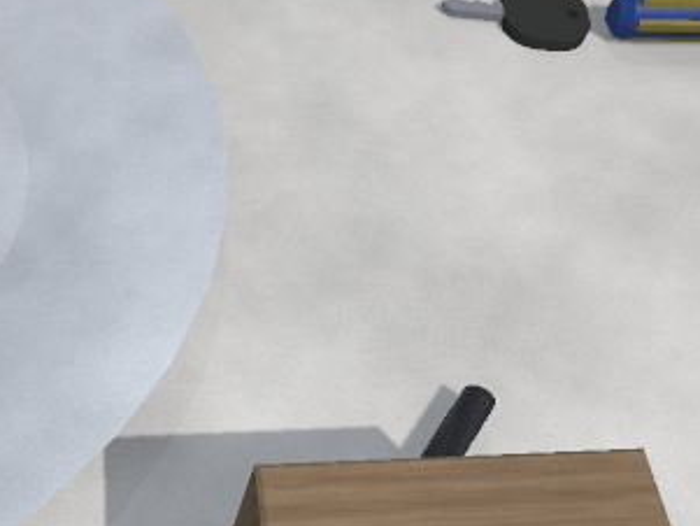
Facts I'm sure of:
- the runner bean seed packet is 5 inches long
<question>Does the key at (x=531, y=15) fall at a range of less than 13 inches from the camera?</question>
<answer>Yes</answer>
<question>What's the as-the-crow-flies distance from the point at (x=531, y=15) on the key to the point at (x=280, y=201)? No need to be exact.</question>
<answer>4 inches</answer>
